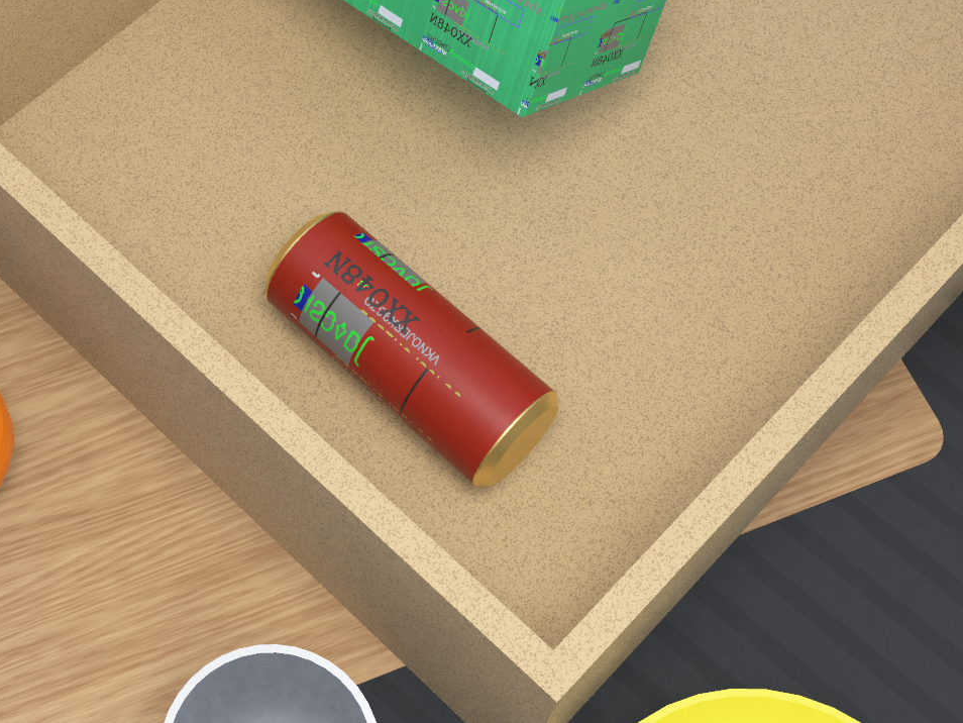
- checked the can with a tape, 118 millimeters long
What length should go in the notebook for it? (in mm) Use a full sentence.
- The true length of the can, not its pixel size, is 118 millimeters.
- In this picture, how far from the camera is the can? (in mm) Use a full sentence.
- The range from the camera to the can is 618 millimeters.
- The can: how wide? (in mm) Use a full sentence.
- In reality, the can is 44 millimeters wide.
